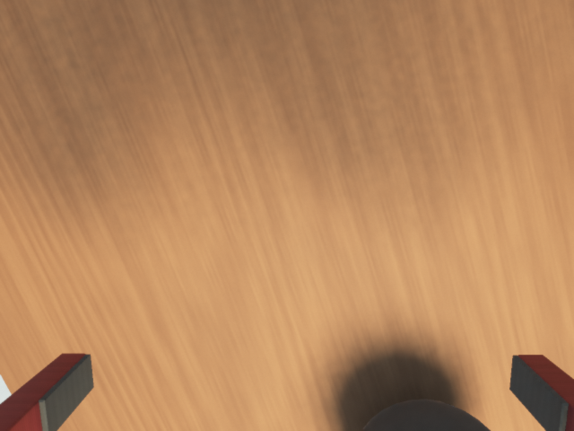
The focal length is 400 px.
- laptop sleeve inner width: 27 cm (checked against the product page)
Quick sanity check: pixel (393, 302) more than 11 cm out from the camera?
yes
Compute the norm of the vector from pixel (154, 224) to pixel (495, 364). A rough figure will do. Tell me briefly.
16 cm
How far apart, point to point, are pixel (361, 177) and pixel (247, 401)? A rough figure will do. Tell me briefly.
Estimated: 12 cm.
